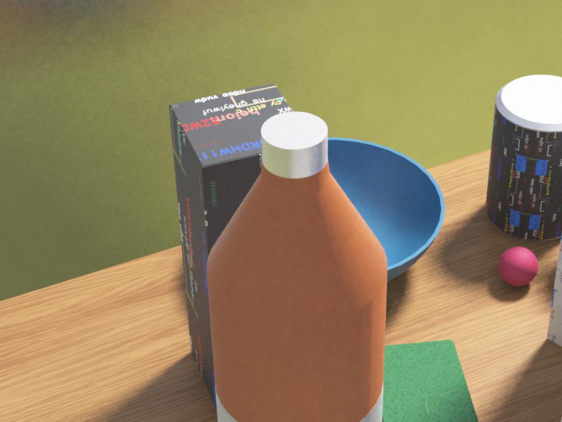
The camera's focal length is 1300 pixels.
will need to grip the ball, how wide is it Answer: 2.9 centimeters
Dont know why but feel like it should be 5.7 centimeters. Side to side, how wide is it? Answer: 2.9 centimeters
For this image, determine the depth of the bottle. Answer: 59.7 centimeters
